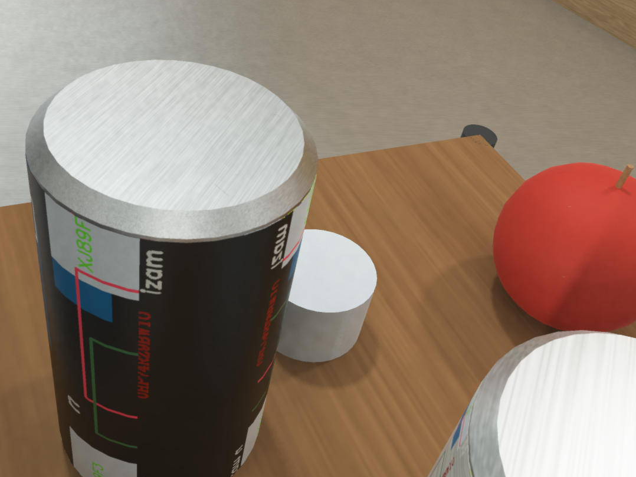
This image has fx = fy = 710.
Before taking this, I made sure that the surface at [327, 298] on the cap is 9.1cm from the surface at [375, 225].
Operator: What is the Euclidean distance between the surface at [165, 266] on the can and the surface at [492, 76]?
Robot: 277.1cm
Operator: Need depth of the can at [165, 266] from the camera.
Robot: 15cm
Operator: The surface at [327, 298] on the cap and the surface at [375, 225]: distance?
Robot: 9.1cm
